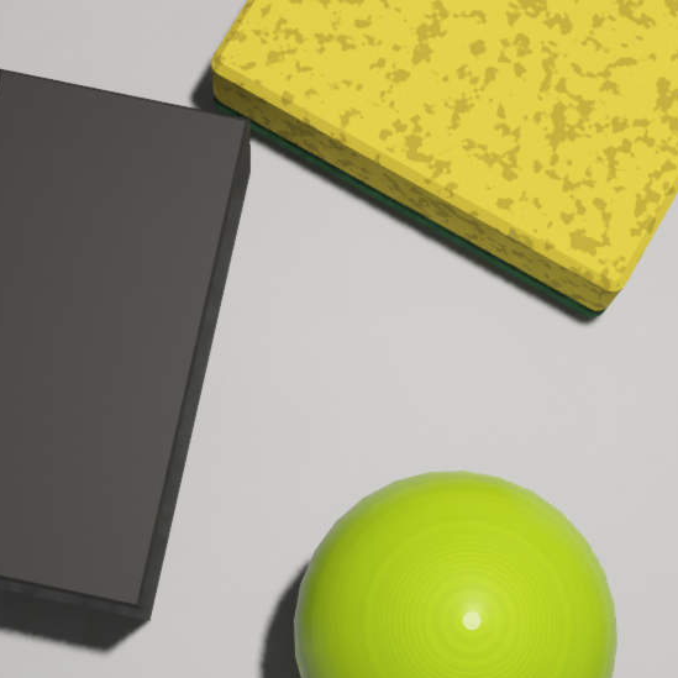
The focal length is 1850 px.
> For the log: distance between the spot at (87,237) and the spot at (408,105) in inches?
3.1 inches
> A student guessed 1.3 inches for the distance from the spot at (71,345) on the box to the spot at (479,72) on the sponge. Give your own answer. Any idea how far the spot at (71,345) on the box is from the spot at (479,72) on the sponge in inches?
4.3 inches
